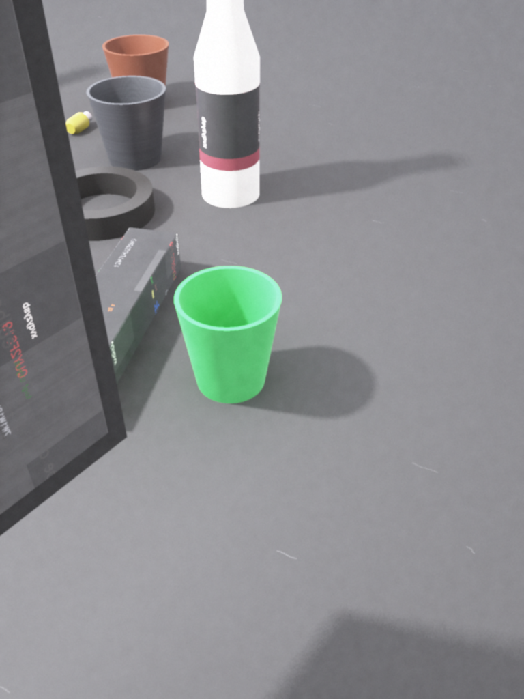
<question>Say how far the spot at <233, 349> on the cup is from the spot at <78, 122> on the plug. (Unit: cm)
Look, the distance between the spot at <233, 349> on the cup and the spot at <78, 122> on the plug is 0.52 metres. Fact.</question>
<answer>52 cm.</answer>
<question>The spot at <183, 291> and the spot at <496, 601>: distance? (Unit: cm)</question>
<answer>27.4 cm.</answer>
